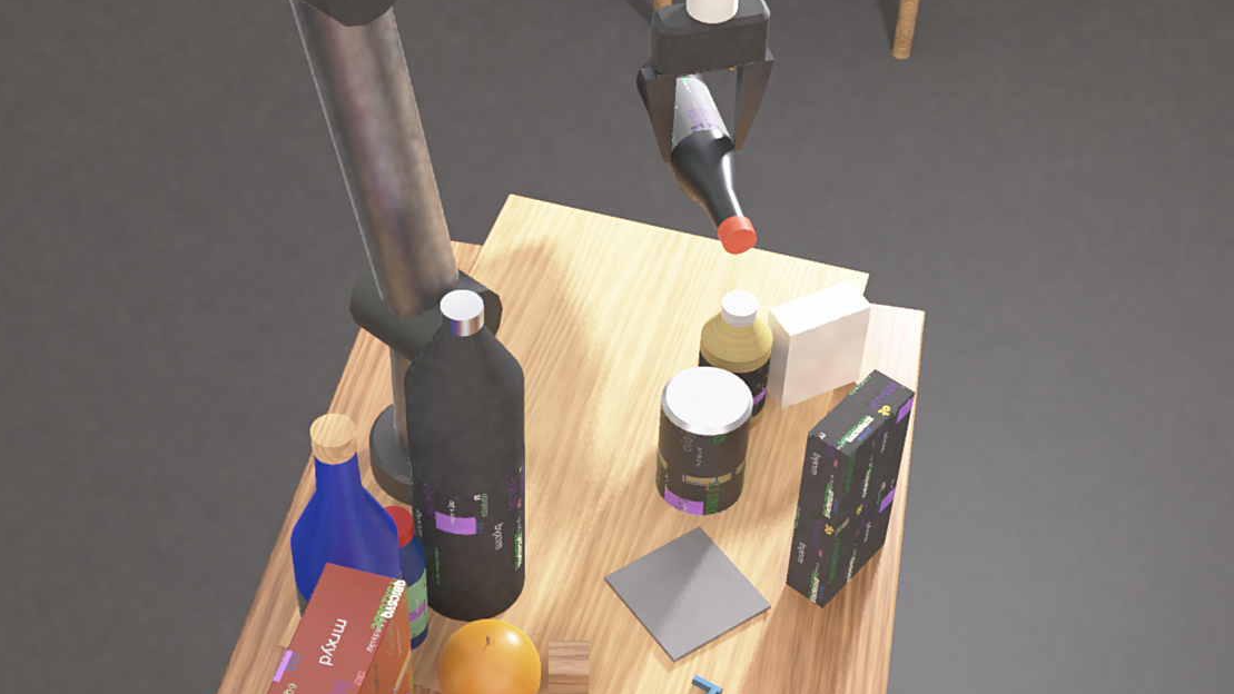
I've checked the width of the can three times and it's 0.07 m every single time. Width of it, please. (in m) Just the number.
0.07
